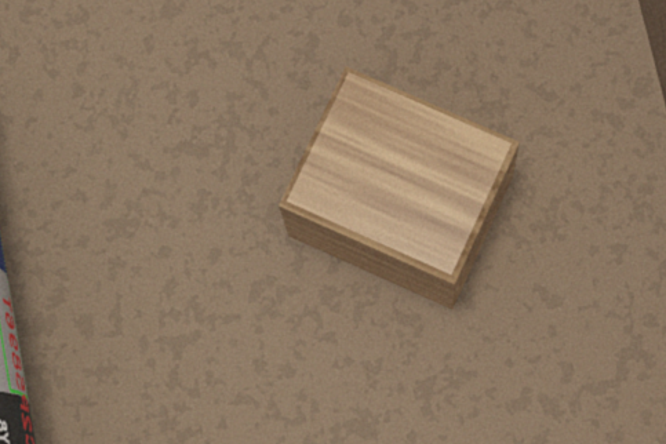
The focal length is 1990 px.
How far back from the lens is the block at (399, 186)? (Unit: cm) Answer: 41.9
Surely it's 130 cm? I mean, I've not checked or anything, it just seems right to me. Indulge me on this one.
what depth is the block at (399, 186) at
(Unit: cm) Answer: 41.9
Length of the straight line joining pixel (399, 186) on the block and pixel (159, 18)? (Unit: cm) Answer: 8.2
